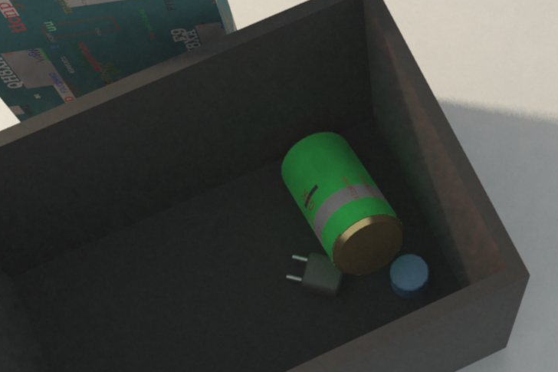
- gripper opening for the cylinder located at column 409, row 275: 33 mm.
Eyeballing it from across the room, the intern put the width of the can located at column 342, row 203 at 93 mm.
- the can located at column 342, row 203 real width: 64 mm.
